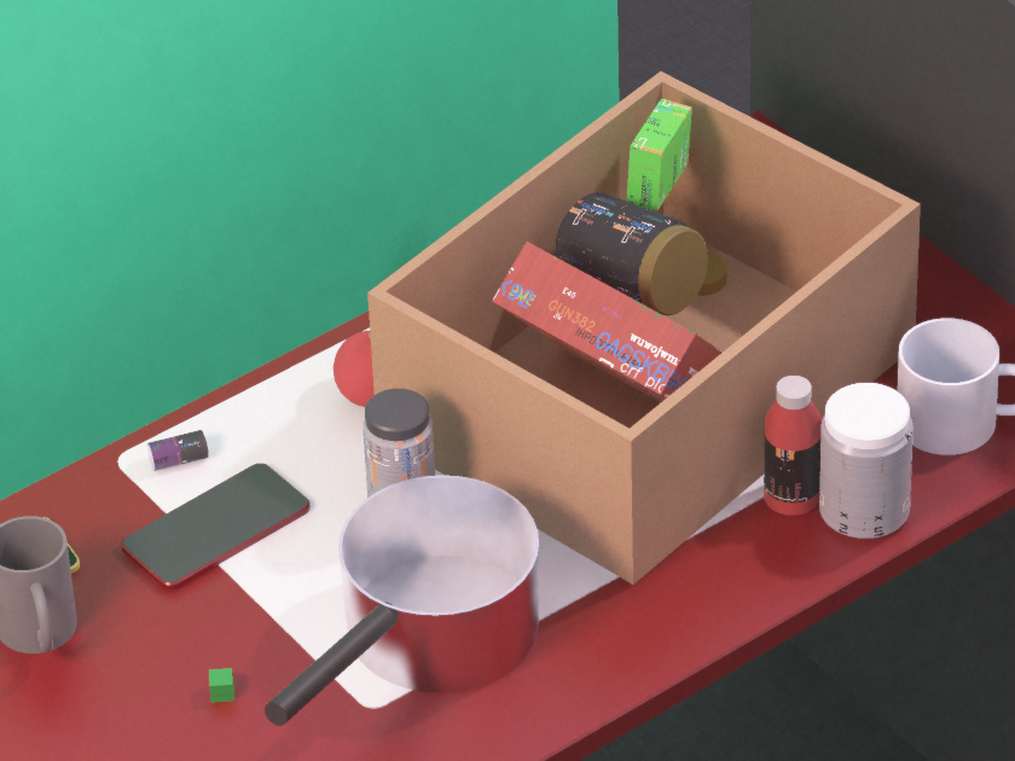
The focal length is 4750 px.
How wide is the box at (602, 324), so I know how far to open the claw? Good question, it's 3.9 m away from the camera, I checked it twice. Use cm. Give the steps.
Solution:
Distance ≈ 390.0 cm (given)
Opposite edges: (587, 361), (624, 295)
Size in pixels = √((624 - 587)² + (361 - 295)²) = 76 px
Real size = distance × size in pixels / focal length = 390.0 × 76 / 4750 = 6.2 cm
